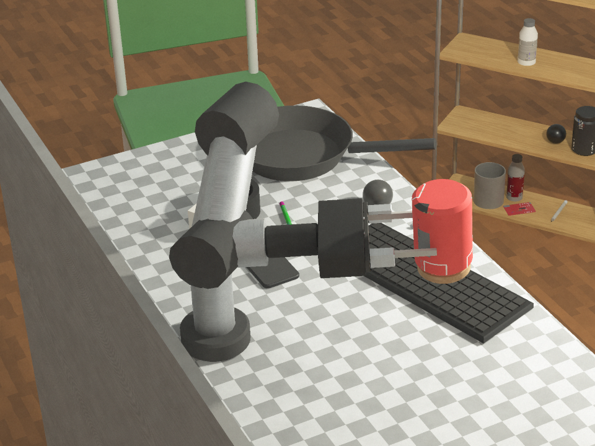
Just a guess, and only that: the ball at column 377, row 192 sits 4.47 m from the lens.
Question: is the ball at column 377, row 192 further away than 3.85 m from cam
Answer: No

